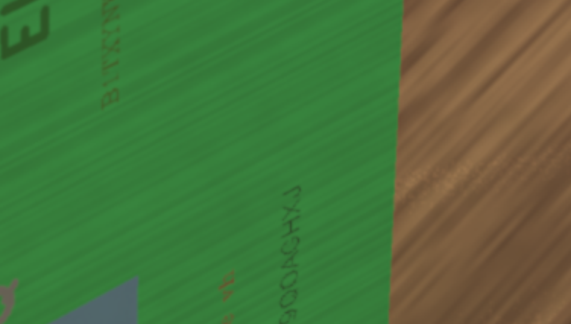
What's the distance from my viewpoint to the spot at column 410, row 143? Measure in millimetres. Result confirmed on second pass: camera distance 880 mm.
880 mm

